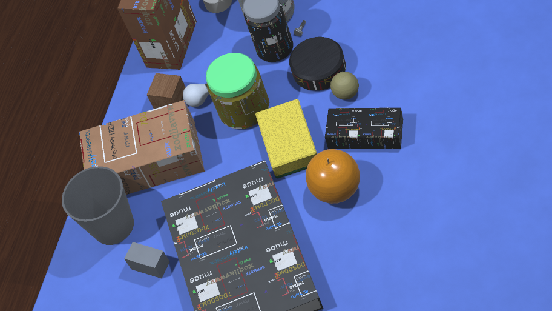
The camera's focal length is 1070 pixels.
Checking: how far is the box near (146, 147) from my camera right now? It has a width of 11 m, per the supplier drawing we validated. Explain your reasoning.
11 m can't be right, so I'll go by the picture.
True span: about 11.1 cm
Endpoints: (130, 116), (151, 186)
Span in pixels = sqrt((151 - 130)^2 + (186 - 116)^2) = 73 px
Depth = focal length * true span / span in pixels = 1070 * 11.1 / 73 = 162.7 cm
